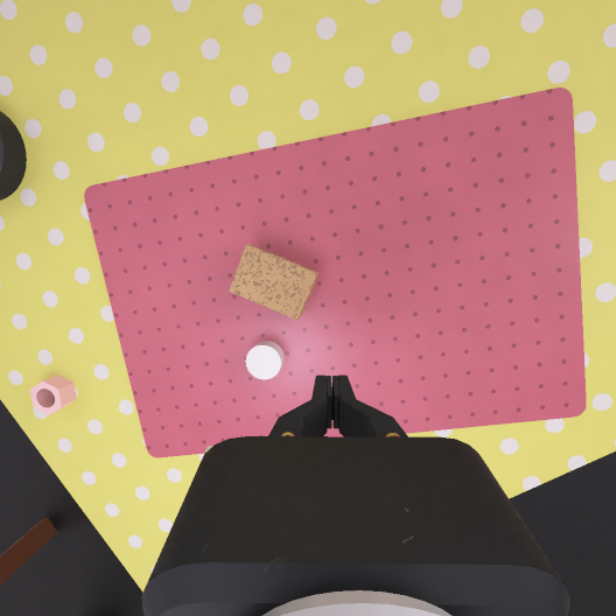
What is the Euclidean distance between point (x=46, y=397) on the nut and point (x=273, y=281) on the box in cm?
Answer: My estimate is 28.2 cm.
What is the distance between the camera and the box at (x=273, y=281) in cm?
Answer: Estimated at 23.5 cm.
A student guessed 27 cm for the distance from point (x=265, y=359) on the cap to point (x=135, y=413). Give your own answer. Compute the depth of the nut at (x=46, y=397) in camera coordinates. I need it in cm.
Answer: Roughly 30.2 cm.
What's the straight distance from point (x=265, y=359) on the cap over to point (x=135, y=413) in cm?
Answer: They're about 16.4 cm apart.
